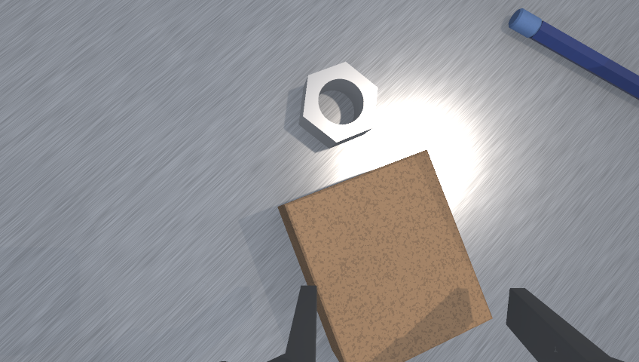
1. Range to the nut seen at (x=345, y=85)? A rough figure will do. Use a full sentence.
The camera sees the nut seen at (x=345, y=85) at a depth of 0.19 m.
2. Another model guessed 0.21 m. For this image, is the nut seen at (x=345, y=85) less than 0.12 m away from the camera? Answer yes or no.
No.
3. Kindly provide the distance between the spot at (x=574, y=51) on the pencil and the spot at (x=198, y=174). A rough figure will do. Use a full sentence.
Measured in 3D, the distance from the spot at (x=574, y=51) on the pencil to the spot at (x=198, y=174) is 0.2 m.
